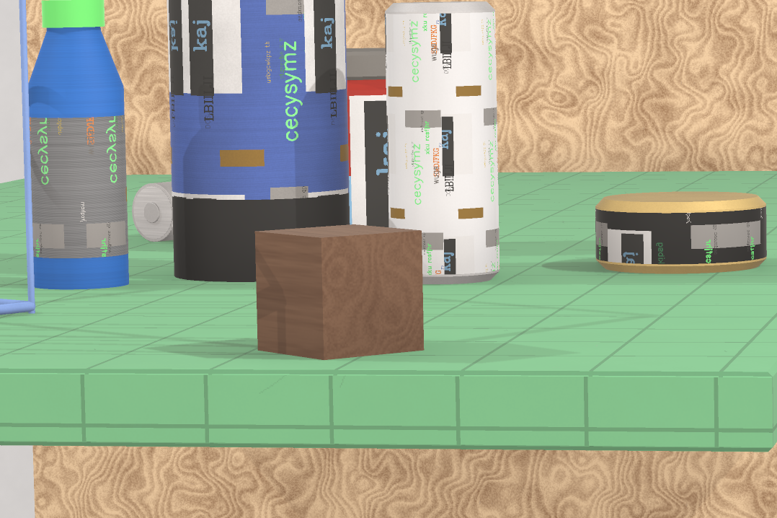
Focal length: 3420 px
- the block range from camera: 133 centimetres.
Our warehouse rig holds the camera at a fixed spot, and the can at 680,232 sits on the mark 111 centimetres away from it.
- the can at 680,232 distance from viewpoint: 111 centimetres.
